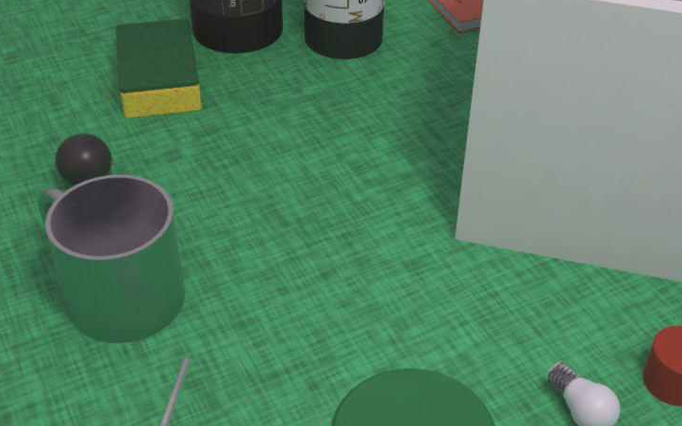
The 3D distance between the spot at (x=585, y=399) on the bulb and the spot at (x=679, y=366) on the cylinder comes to 6.7 centimeters.
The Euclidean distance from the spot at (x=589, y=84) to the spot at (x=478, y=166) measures 10.5 centimeters.
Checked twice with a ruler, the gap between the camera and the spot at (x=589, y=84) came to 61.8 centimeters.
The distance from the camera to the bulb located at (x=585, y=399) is 59.9 centimeters.
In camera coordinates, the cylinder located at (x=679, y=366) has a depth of 61 centimeters.
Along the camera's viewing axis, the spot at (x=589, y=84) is 61.8 centimeters out.
